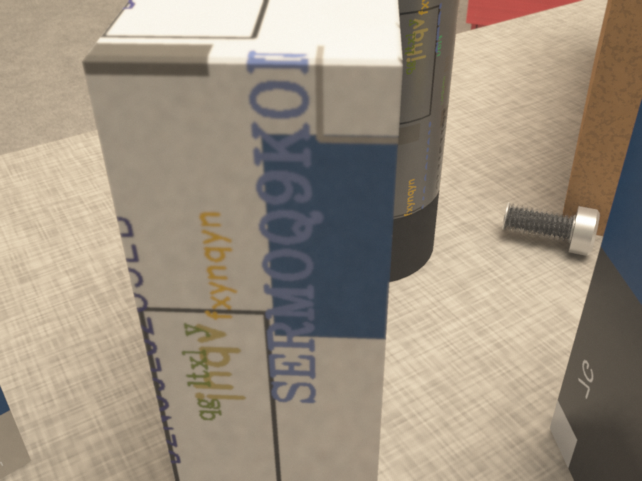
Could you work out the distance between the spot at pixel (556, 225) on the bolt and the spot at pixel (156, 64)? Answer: 304 mm.
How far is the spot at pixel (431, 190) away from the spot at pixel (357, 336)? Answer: 207 mm.
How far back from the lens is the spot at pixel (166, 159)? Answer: 134 mm.
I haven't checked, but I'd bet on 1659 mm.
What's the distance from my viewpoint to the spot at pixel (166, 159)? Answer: 134 mm.
